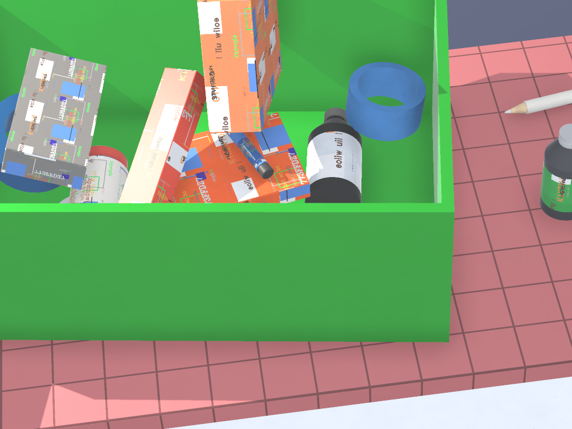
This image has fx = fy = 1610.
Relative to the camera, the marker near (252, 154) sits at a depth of 6.1 feet.
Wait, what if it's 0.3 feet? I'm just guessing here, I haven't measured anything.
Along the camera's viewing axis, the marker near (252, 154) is 6.1 feet out.
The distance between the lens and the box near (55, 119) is 6.1 feet.
